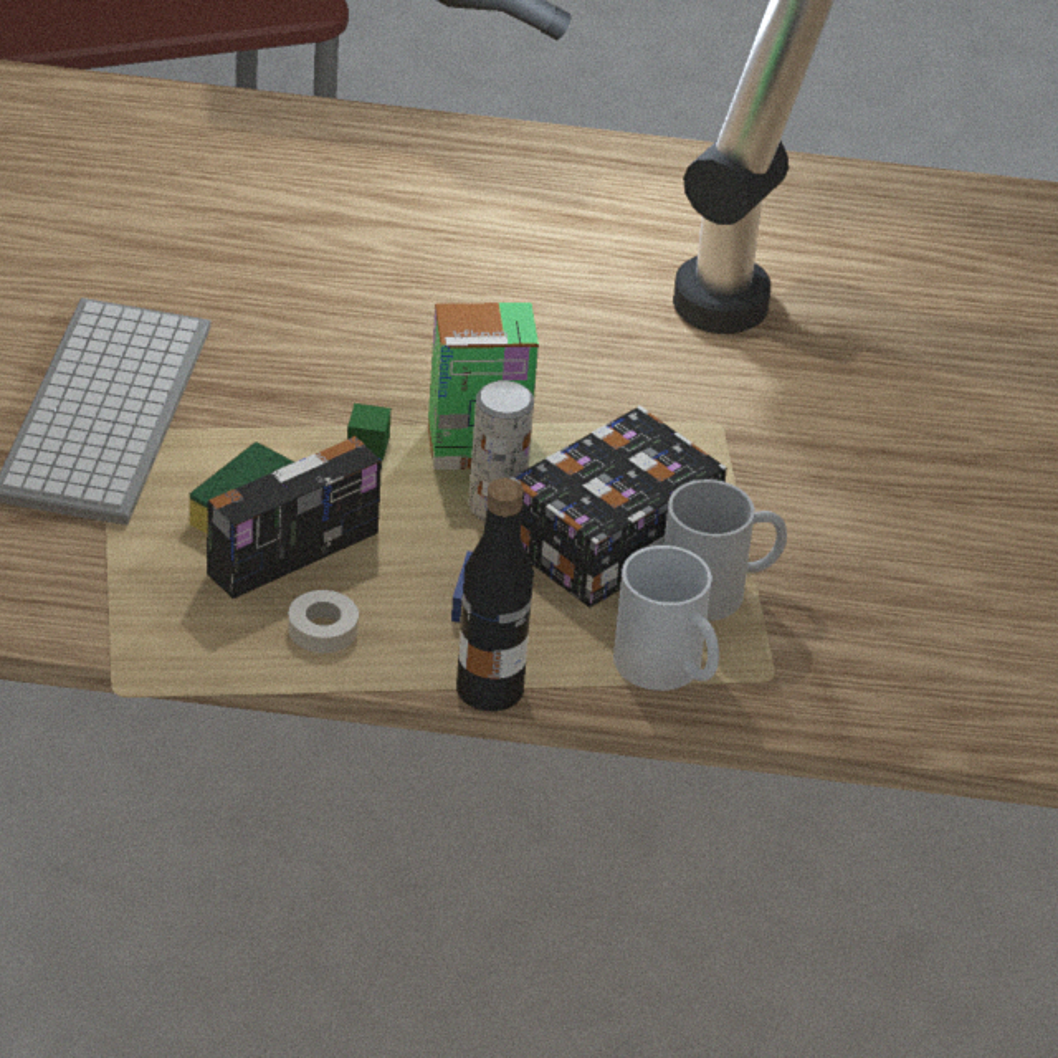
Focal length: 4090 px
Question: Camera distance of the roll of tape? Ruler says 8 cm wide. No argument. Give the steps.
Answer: Real span ≈ 8.0 cm (given)
Opposite edges: (290, 621), (357, 621)
Apparent span = 357 - 290 = 67 px
Distance from the camera = focal length × real span / apparent span = 4090 × 8.0 / 67 = 488.4 cm
